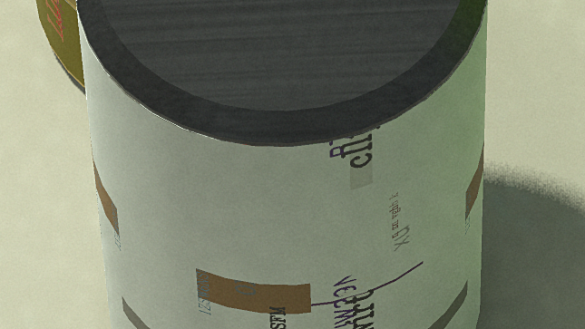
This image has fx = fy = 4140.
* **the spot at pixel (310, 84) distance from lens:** 722 millimetres
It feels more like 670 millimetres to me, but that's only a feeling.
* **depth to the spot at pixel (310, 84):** 722 millimetres
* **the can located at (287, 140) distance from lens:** 719 millimetres
